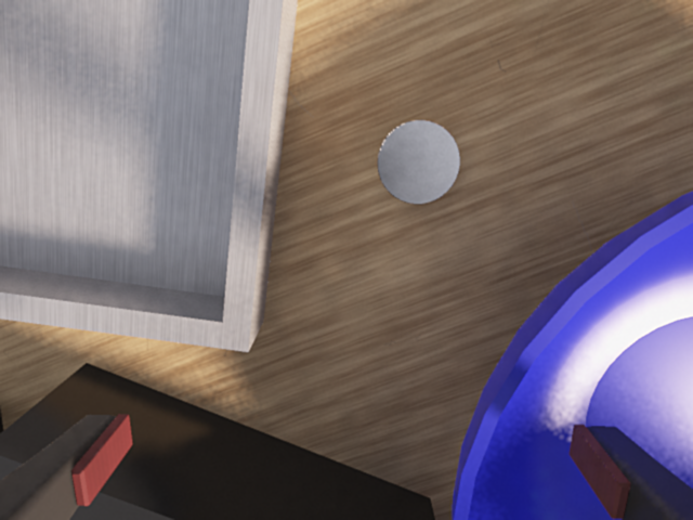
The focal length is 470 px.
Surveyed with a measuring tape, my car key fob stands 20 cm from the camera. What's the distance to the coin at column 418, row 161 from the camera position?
12.9 cm
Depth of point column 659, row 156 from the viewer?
13 cm
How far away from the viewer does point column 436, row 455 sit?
15.4 cm
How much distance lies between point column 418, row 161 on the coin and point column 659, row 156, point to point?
6.8 cm
